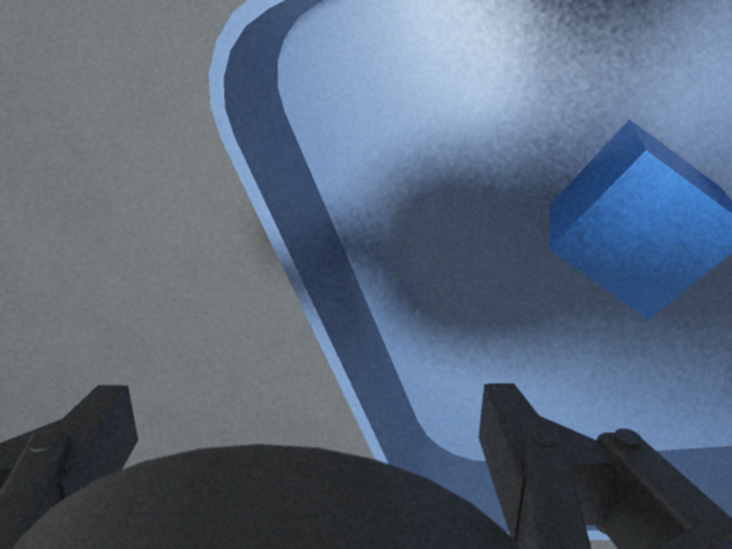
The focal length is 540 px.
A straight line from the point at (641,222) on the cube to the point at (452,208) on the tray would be 69 mm long.
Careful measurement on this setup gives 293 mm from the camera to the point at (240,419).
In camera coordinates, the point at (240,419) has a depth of 293 mm.
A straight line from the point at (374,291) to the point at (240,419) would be 121 mm long.
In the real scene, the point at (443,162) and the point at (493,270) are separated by 45 mm, point to point.
